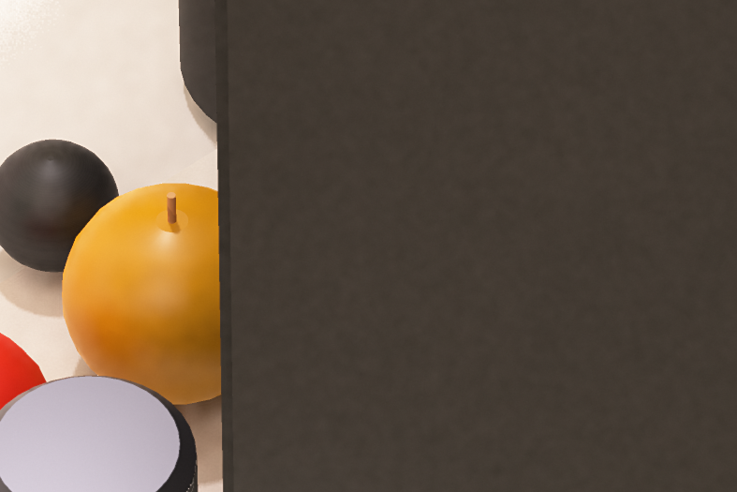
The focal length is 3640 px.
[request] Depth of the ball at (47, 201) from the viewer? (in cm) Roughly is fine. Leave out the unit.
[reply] 107
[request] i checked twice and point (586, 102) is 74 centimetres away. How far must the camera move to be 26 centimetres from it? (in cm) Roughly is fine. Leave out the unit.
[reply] 48
